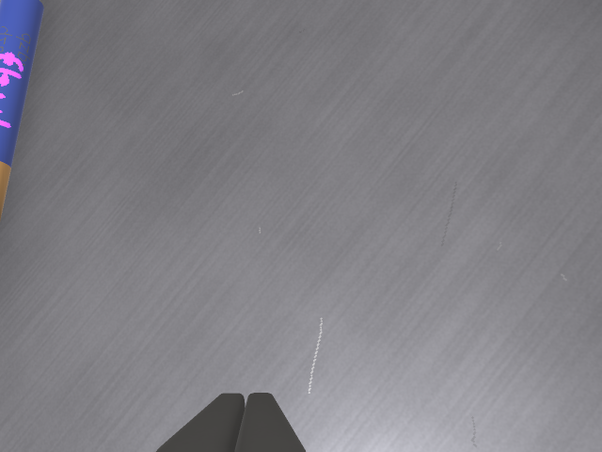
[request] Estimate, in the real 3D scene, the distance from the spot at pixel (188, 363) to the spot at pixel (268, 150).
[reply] around 6.4 cm
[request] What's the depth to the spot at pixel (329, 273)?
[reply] around 12.9 cm
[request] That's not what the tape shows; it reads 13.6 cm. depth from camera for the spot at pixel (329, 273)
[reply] 13.6 cm
